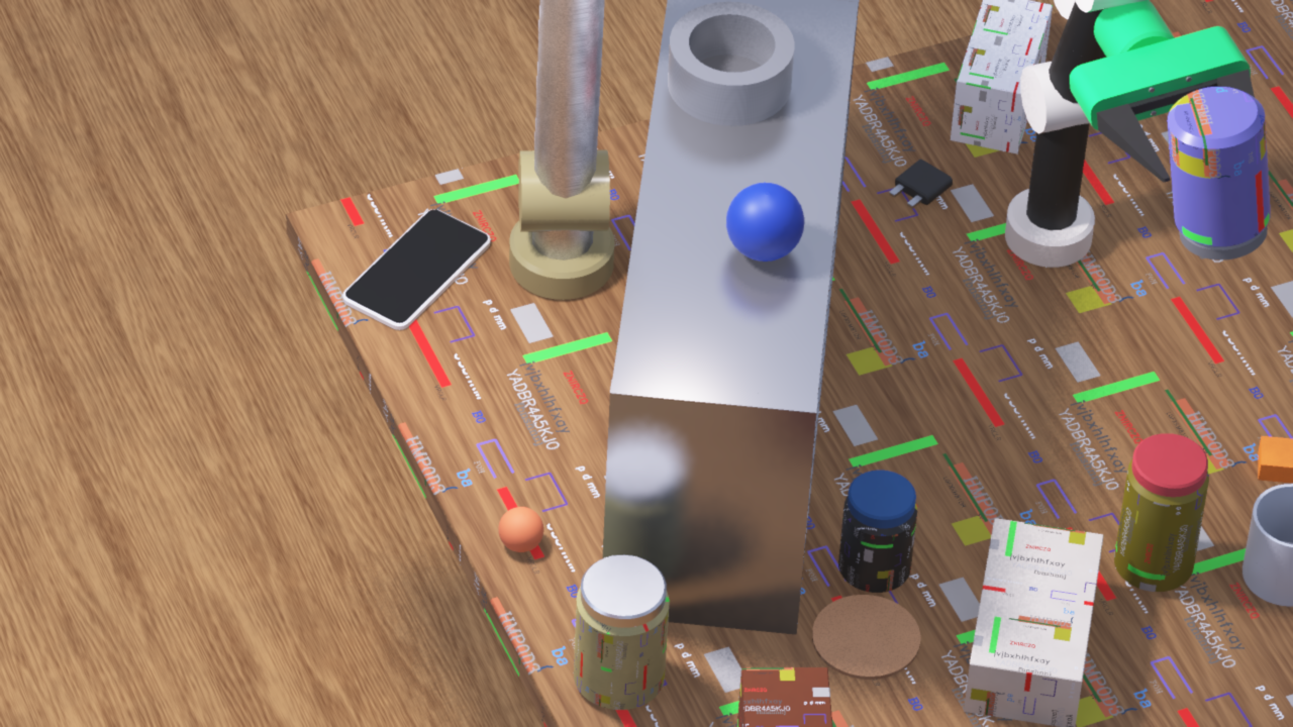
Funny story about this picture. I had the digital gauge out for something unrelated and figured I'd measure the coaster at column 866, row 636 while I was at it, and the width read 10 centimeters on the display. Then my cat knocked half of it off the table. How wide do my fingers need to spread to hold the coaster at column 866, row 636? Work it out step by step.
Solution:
Actual size ~ 10.0 cm (from the question)
Answer: 10.0 cm
